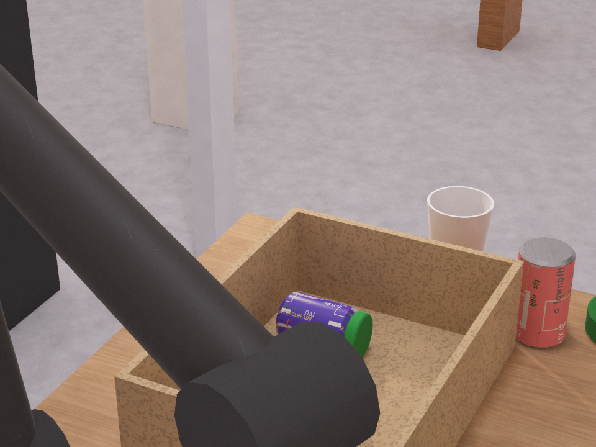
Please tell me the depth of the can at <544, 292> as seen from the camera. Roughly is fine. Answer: 55 in
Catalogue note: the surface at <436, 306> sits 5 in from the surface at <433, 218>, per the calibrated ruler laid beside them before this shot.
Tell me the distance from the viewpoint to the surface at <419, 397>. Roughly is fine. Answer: 53 in
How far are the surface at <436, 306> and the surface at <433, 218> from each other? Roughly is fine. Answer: 5 in
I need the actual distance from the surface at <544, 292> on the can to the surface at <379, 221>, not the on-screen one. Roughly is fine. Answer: 84 in
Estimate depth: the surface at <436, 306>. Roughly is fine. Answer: 57 in
